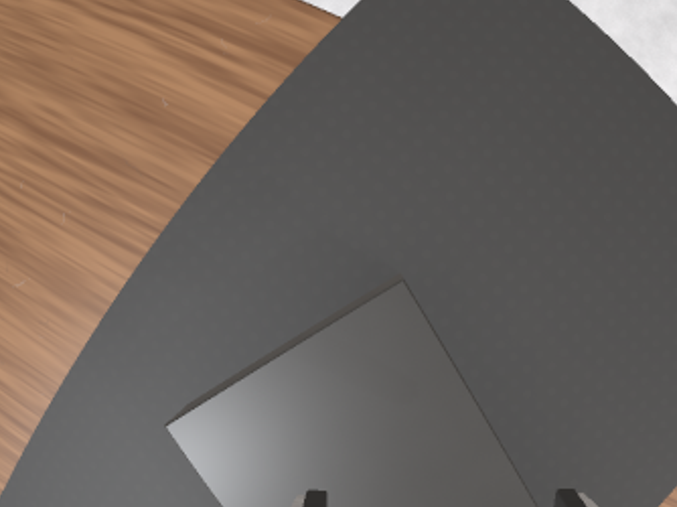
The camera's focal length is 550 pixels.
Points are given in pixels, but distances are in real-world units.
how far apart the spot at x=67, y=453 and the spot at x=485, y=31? 0.279 metres.
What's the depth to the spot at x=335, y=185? 0.226 metres.
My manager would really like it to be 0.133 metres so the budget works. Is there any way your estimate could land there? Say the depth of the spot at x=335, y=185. 0.226 metres.
